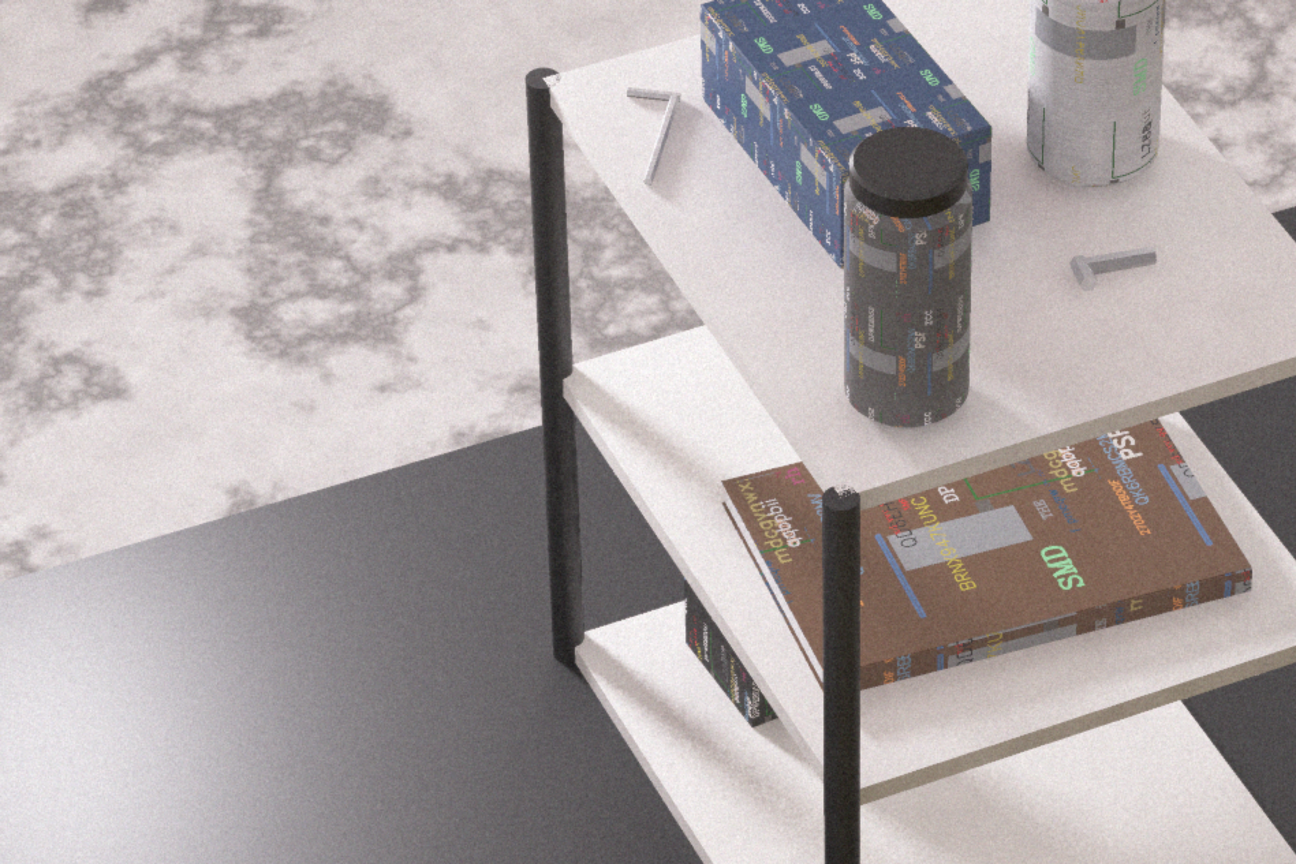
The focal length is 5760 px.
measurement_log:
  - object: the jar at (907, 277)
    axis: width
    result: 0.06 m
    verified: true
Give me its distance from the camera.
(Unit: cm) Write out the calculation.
Actual size ≈ 6.0 cm, as given
Endpoints: (844, 277), (970, 277)
Size in pixels = 970 - 844 = 126 px
Distance from the camera = focal length × actual size / size in pixels = 5760 × 6.0 / 126 = 274.3 cm
